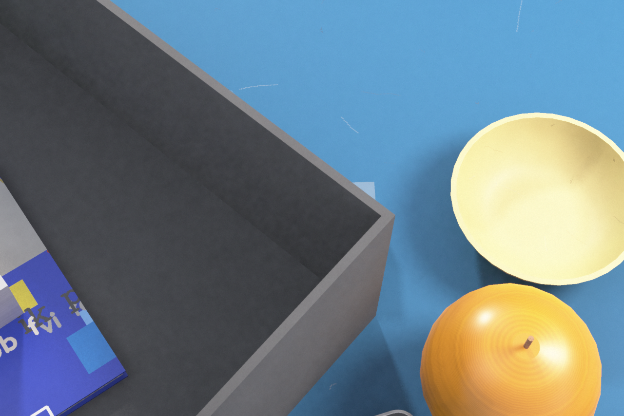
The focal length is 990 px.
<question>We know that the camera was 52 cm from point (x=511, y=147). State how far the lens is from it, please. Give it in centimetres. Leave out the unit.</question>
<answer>52</answer>
